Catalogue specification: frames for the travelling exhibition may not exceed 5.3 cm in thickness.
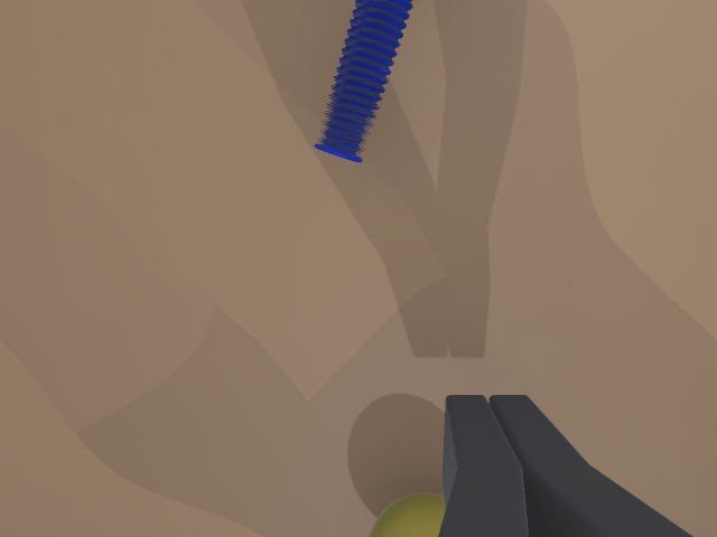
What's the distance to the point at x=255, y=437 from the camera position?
11.4 cm.
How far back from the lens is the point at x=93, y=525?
12.2 cm.
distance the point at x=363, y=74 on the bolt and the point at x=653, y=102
6 cm.
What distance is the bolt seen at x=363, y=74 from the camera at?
7.8 cm.
